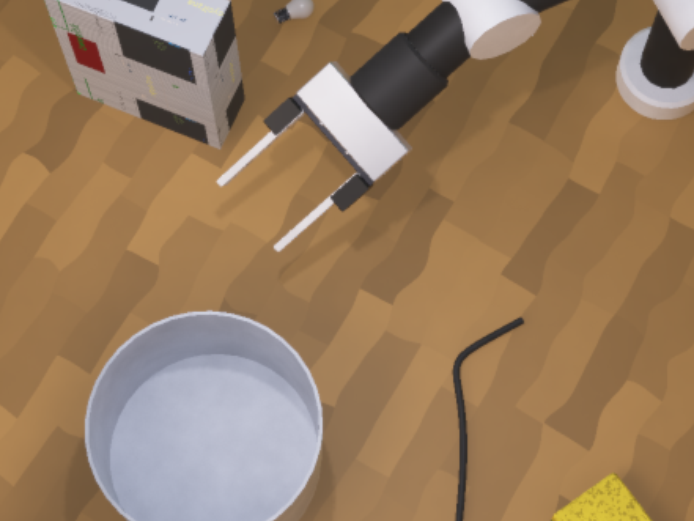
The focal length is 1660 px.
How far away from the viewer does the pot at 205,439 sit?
approximately 1.51 m
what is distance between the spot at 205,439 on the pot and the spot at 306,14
approximately 0.43 m
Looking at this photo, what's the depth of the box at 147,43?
approximately 1.44 m
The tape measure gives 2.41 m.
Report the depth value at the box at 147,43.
2.41 m
